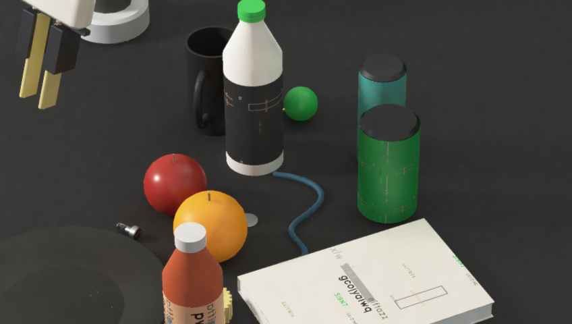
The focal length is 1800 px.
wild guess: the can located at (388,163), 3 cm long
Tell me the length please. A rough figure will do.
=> 13 cm
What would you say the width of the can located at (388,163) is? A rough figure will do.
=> 6 cm
